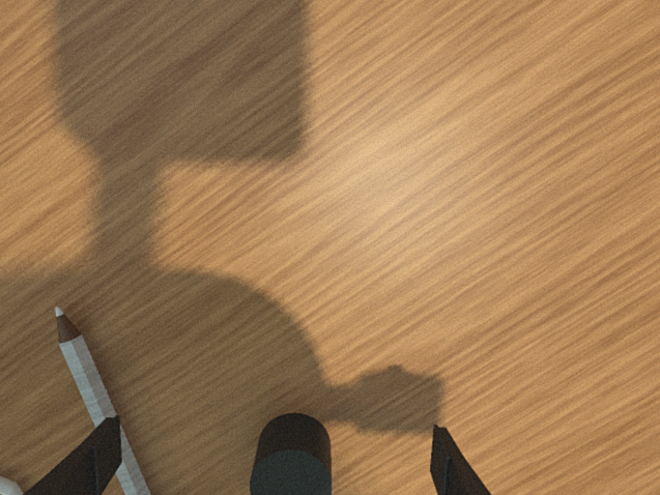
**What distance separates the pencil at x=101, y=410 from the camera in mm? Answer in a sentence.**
I'd estimate 165 millimetres.

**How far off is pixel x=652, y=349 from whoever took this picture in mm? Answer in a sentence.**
It's about 173 millimetres away.

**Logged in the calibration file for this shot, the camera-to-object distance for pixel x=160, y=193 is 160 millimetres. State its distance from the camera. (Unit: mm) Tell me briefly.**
160 millimetres, as you mentioned.

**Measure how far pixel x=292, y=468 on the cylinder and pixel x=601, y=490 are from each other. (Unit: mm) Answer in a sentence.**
It comes to 119 millimetres.

